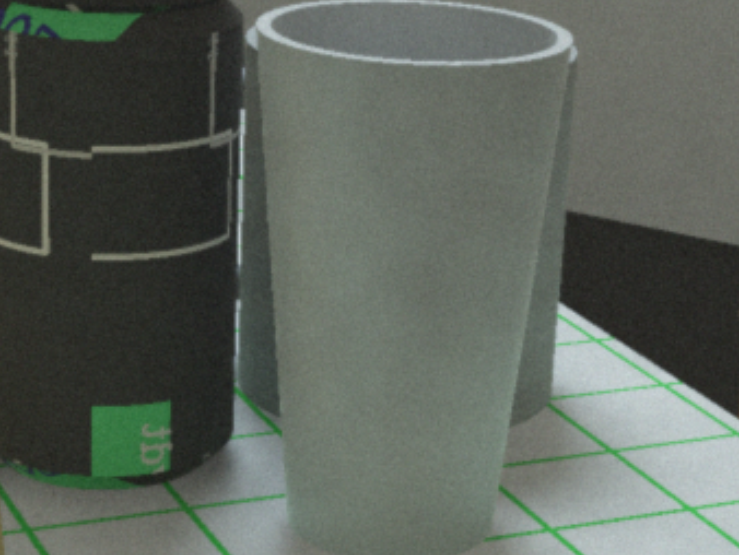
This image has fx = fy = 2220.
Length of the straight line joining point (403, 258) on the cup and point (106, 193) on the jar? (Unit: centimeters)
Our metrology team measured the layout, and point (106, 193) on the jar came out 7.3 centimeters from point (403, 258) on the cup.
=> 7.3 centimeters
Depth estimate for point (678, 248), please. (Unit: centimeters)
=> about 398.8 centimeters
